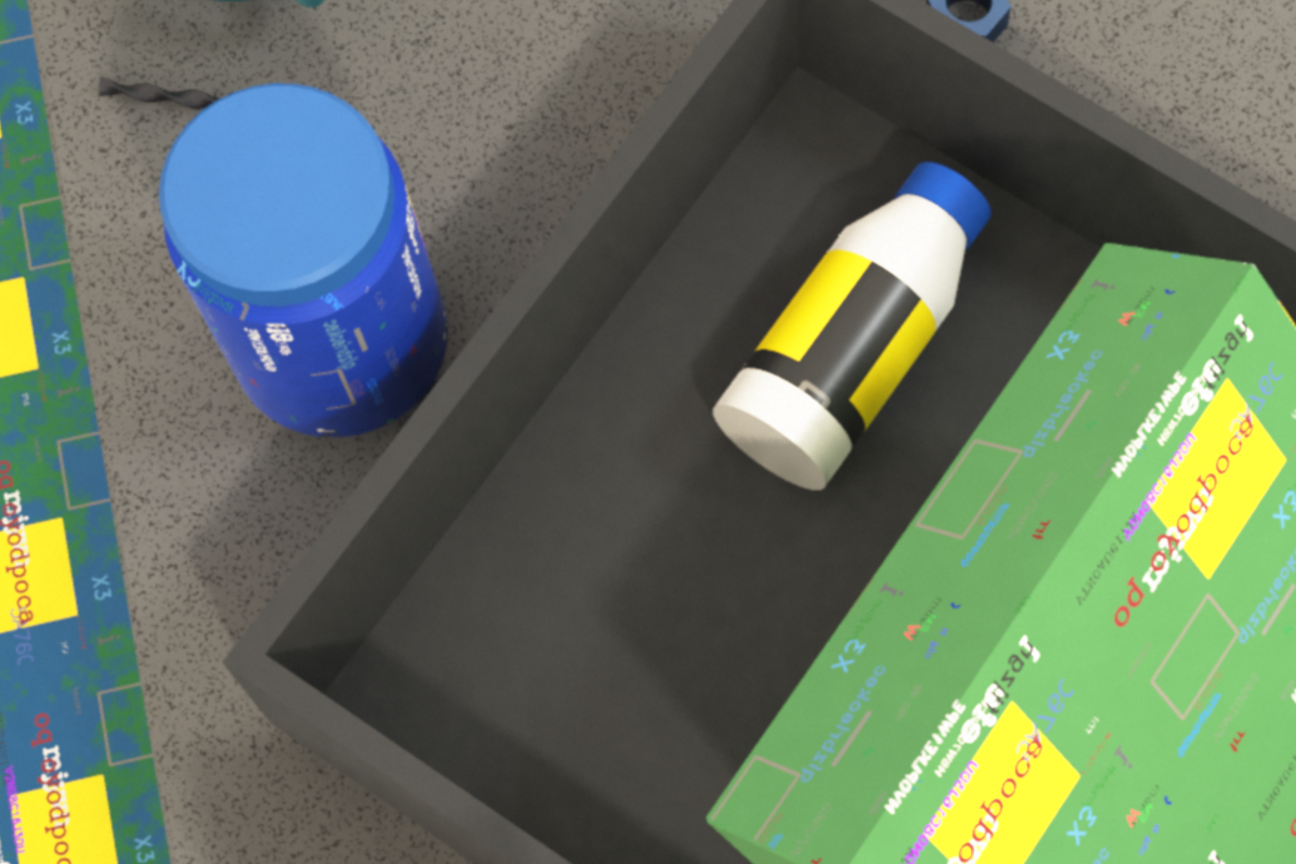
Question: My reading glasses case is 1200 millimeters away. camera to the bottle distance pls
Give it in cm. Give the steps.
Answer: Actual span ≈ 4.3 cm
Endpoints: (806, 281), (915, 359)
Apparent span = sqrt((915 - 806)^2 + (359 - 281)^2) = 134 px
Focal length ≈ 2530 px
Distance from the camera = focal length * actual span / apparent span = 2530 * 4.3 / 134 = 81.2 cm
